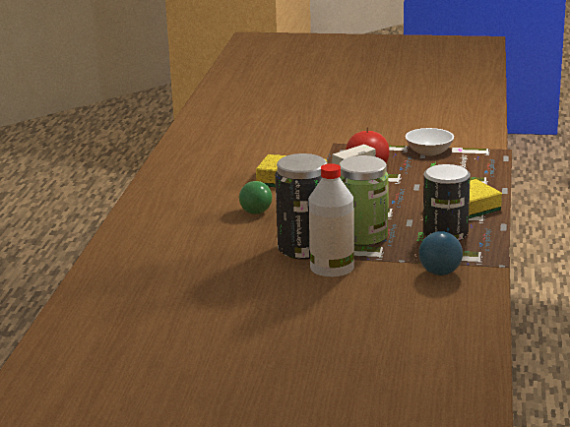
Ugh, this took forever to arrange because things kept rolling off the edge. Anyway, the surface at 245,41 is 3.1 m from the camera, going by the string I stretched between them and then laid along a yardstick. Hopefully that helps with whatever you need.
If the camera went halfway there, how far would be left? 1.55 m.
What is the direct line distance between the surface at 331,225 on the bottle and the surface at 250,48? 1.26 m.
